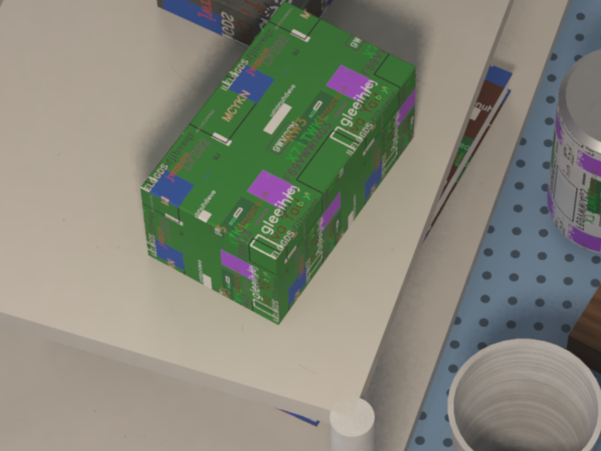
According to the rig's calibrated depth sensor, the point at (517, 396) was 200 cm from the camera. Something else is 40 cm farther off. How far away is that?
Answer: 240 cm.
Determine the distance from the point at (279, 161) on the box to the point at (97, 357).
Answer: 38 cm.
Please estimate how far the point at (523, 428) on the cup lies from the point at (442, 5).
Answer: 32 cm.
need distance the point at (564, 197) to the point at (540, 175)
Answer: 8 cm.
